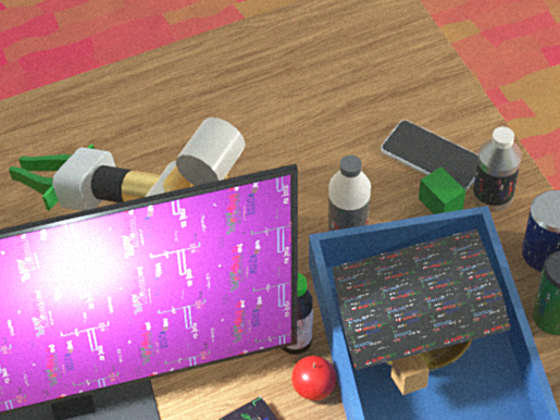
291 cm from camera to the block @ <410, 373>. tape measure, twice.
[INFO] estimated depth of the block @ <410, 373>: 291 cm
